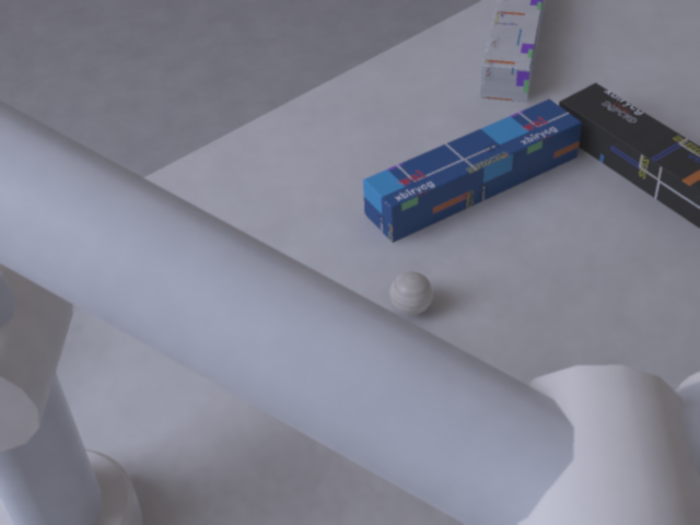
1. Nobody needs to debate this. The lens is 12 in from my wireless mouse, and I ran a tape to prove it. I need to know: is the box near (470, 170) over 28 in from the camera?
yep
